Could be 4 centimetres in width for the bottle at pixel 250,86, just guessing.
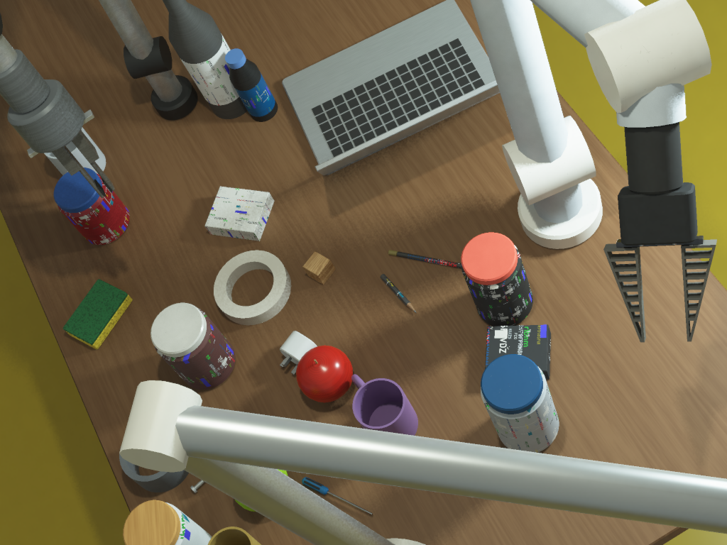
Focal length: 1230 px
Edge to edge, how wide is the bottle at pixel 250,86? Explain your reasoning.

Depth ≈ 195.3 cm
Edge pixels: (236, 92), (262, 77)
Size in the image = sqrt((262 - 236)^2 + (92 - 77)^2) = 30 px
True size = depth * size in the image / focal length = 195.3 * 30 / 1230 = 4.8 cm
